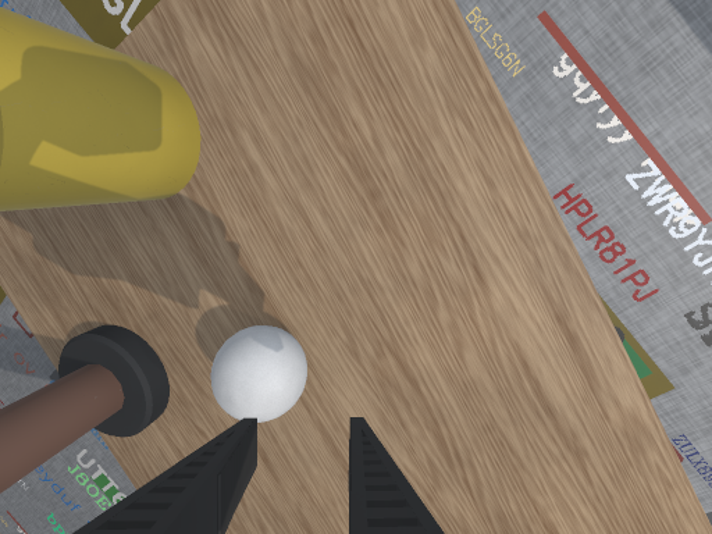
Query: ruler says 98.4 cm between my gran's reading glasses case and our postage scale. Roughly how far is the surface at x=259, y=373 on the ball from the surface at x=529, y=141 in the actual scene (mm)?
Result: It's about 183 millimeters.
